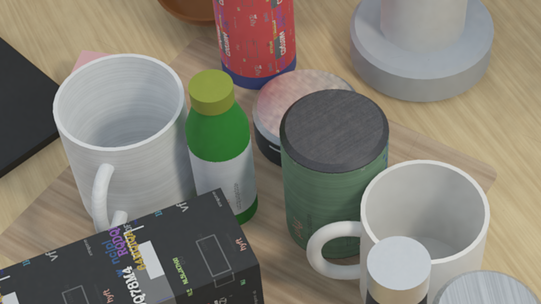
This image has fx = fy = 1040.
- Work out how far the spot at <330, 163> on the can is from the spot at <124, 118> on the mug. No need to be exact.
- ~8in
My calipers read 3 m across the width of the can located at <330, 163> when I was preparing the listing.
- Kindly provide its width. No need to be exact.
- Roughly 3in. The 3 m figure must have the wrong number or unit.
